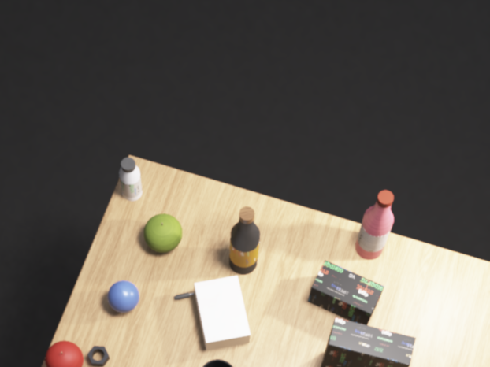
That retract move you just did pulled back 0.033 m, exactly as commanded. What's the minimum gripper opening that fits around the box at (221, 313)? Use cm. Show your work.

Distance from the camera ≈ 221.0 cm
Edge pixels: (199, 317), (243, 308)
Size in the image = √((243 - 199)² + (317 - 308)²) = 45 px
Focal length ≈ 1080 px
True size = distance from the camera × size in the image / focal length = 221.0 × 45 / 1080 = 9.2 cm
